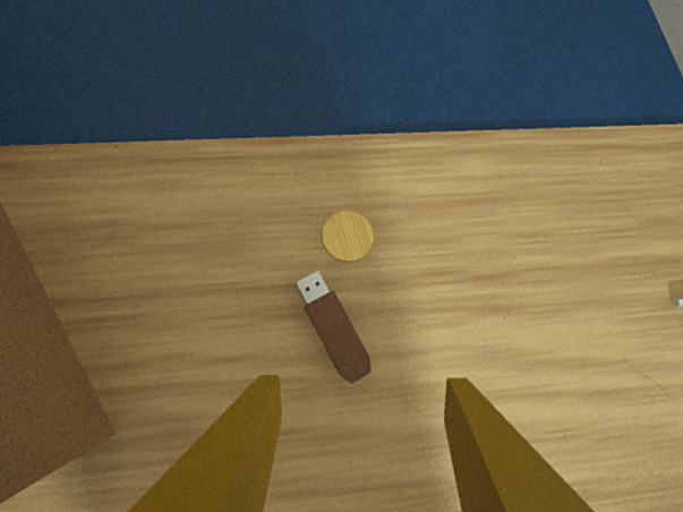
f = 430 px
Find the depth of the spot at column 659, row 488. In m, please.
around 0.214 metres
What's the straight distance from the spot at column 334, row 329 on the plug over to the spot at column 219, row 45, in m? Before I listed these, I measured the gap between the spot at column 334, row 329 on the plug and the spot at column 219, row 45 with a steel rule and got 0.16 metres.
0.16 metres
